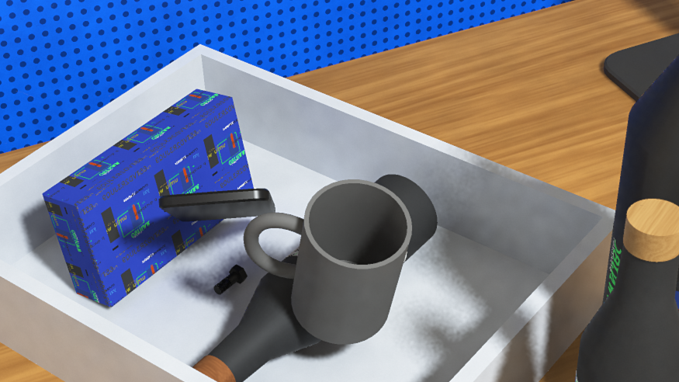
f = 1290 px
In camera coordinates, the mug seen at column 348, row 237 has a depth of 34 inches.
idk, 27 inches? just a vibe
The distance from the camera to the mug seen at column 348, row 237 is 34 inches.
